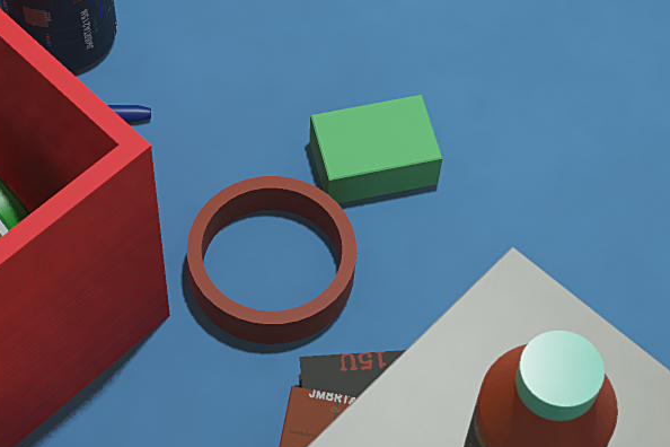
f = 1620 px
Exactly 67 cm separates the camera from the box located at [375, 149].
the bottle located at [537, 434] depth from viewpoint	44.2 cm
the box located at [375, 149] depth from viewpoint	67 cm
